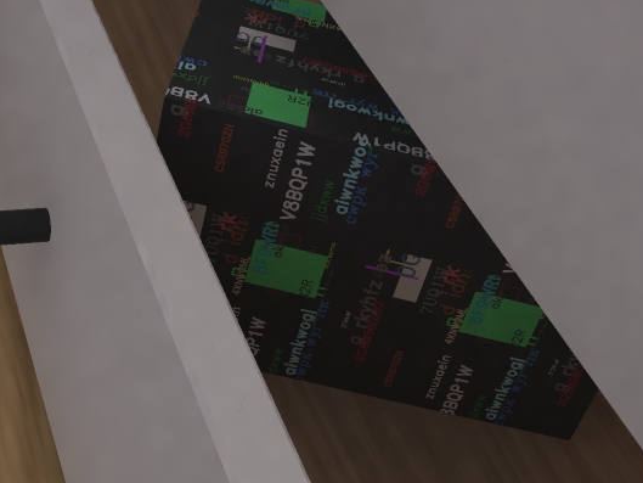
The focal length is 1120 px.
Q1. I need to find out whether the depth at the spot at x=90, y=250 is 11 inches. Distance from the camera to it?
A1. ~9 inches

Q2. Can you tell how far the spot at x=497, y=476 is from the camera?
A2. ~11.7 inches

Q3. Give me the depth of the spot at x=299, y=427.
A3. ~11.5 inches

